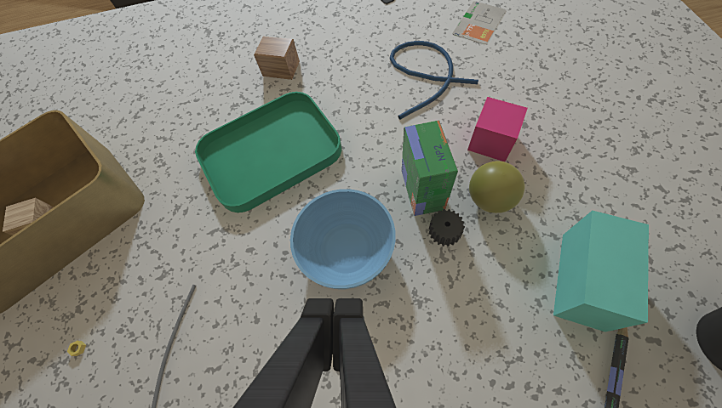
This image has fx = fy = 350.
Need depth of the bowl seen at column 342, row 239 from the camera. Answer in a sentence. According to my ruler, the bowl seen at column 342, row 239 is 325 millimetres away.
Seen from the camera, the bowl seen at column 342, row 239 lies at a depth of 325 millimetres.
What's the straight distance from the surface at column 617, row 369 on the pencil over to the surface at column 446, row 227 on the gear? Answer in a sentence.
Taking depth into account, the surface at column 617, row 369 on the pencil and the surface at column 446, row 227 on the gear are 159 millimetres apart.
